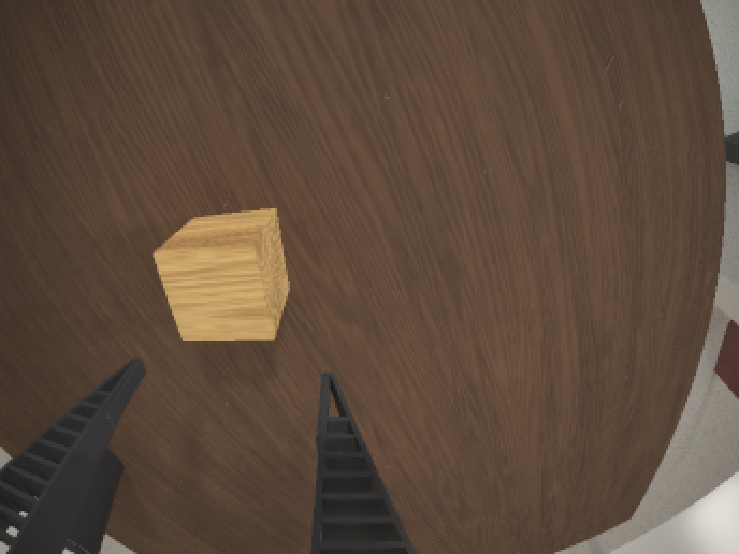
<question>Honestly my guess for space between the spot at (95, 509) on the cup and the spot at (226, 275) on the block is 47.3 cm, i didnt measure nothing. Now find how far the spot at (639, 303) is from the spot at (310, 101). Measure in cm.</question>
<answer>21.1 cm</answer>
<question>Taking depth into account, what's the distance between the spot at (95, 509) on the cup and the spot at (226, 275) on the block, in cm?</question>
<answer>25.4 cm</answer>
